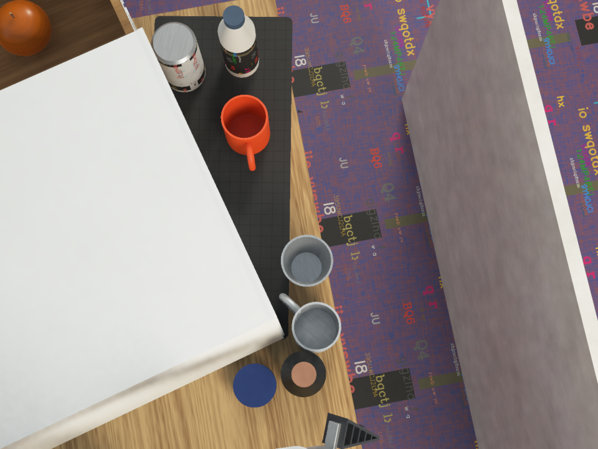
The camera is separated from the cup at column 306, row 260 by 1193mm.
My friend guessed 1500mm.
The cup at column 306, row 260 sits 1193mm from the camera.
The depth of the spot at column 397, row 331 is 1877mm.
